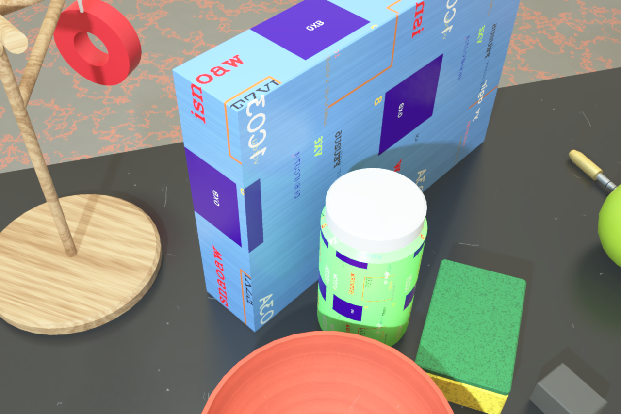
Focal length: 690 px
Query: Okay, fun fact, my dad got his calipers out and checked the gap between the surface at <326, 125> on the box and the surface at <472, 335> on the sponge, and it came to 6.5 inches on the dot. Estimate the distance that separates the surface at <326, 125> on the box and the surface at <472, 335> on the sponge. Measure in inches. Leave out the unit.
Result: 6.5
